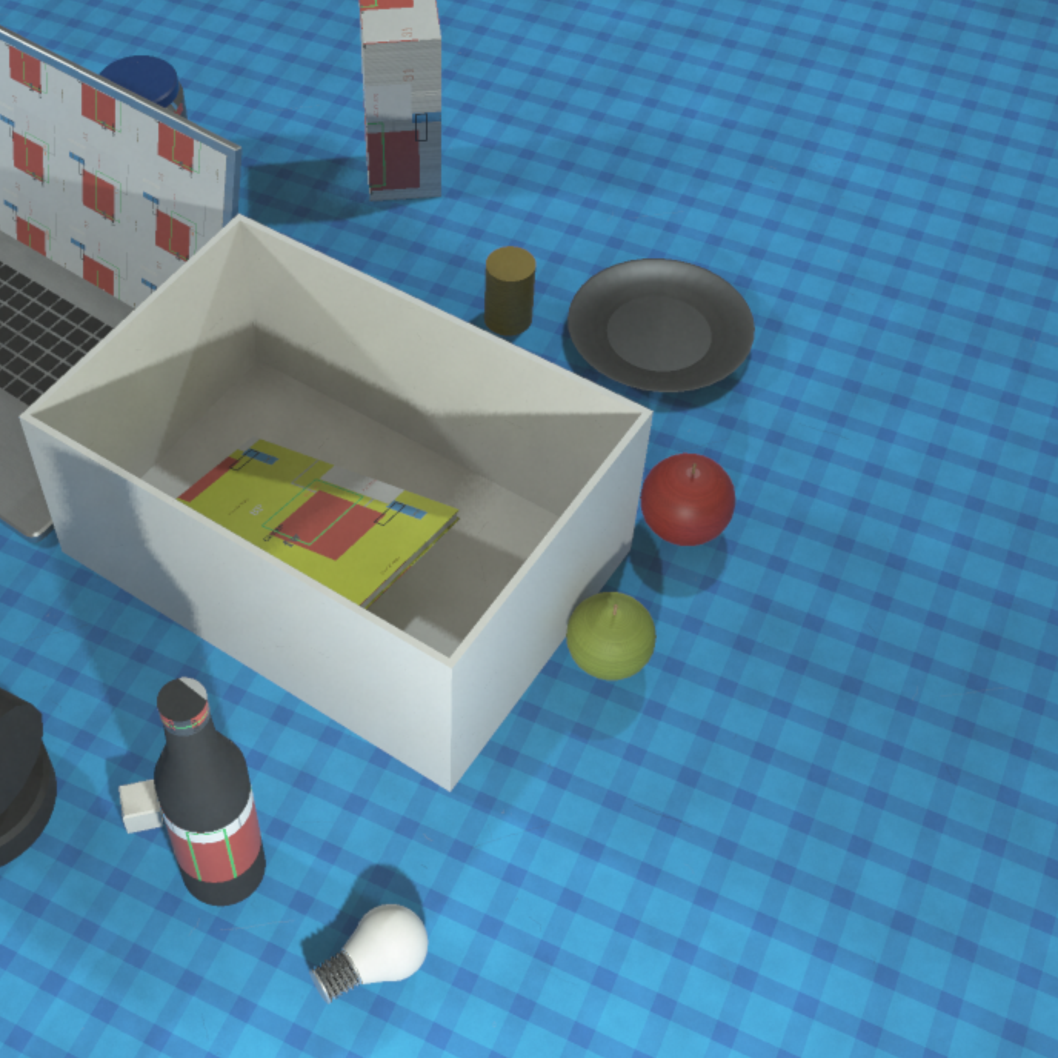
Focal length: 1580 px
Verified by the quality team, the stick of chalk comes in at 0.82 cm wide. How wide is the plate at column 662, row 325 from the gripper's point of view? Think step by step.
Depth ≈ 139.4 cm
Endpoints: (569, 325), (754, 325)
Size in the image = 754 - 569 = 185 px
Real size = depth * size in the image / focal length = 139.4 * 185 / 1580 = 16.3 cm
